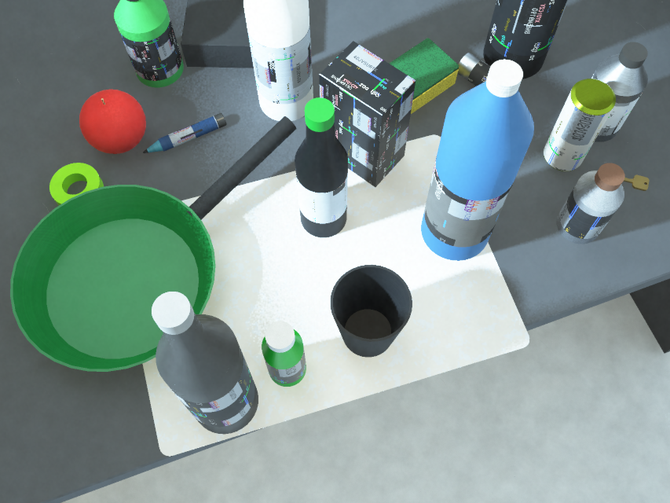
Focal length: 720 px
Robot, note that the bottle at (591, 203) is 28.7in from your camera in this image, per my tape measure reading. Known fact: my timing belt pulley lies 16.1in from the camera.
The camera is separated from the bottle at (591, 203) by 28.7in.
